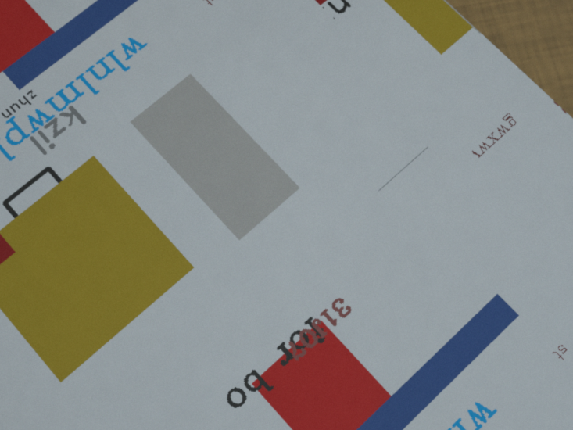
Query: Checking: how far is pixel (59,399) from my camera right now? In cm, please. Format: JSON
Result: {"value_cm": 21.8}
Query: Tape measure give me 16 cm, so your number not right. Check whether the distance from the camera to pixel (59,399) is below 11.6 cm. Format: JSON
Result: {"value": false}
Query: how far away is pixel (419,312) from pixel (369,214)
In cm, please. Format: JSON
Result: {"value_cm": 2.1}
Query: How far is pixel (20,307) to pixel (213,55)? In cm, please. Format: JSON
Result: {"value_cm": 6.4}
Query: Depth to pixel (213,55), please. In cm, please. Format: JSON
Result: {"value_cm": 18.1}
